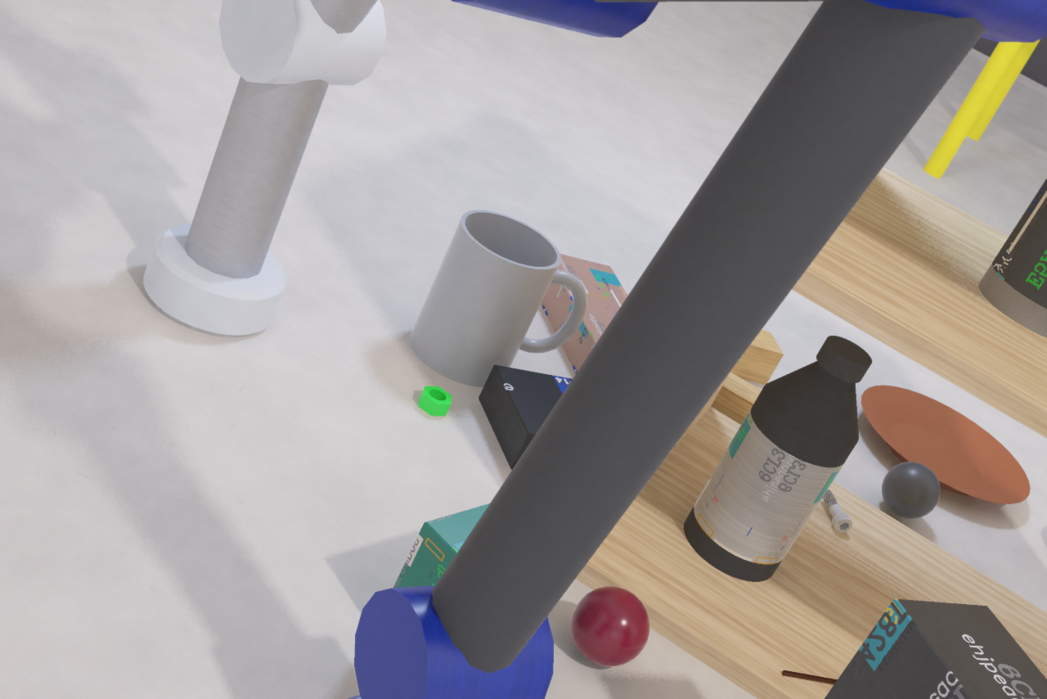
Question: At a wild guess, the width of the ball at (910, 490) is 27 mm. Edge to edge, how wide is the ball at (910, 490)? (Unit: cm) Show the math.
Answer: Distance ≈ 103.2 cm
Edge pixels: (882, 490), (940, 490)
Span in pixels = 940 − 882 = 58 px
Focal length ≈ 1390 px
True span = distance × span in pixels ÷ focal length = 103.2 × 58 ÷ 1390 = 4.3 cm
